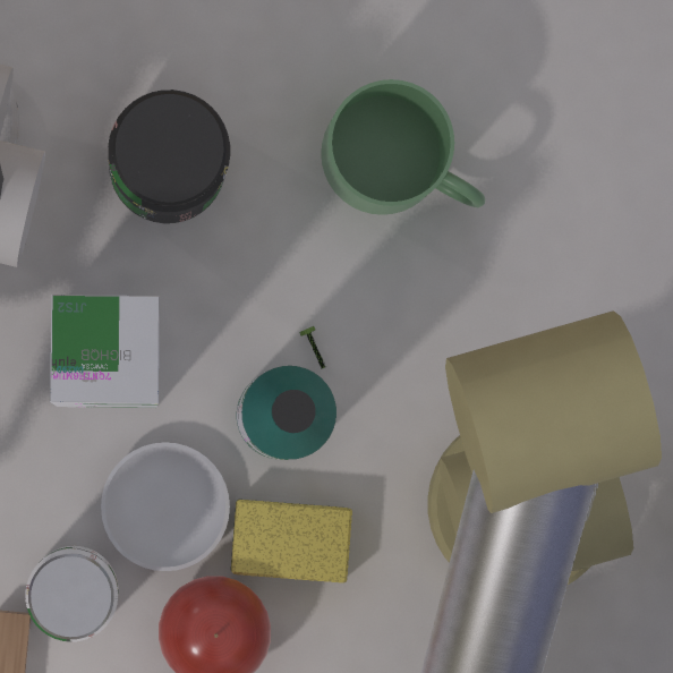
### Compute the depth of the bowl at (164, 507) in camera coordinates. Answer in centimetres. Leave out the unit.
234

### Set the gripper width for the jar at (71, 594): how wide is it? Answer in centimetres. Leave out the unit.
6

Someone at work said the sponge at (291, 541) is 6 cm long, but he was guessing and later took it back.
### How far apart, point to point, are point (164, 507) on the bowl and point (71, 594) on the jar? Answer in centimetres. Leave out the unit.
14

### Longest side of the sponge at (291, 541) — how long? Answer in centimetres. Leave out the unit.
9

